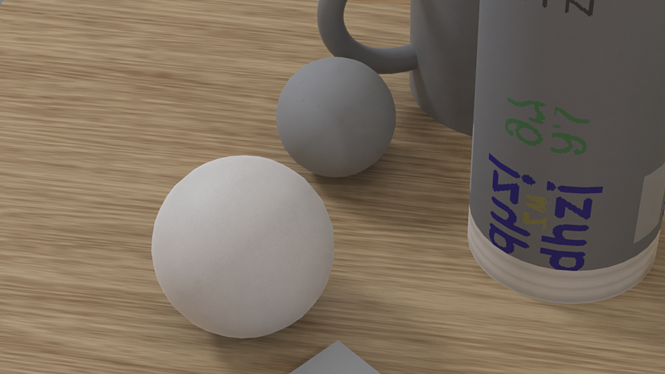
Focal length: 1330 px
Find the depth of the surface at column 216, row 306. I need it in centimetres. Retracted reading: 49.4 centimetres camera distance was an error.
Close to 39.2 centimetres.
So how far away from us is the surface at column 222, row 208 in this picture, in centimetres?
Depth: 38.9 centimetres.
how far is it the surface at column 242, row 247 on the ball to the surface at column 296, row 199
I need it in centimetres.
2.3 centimetres
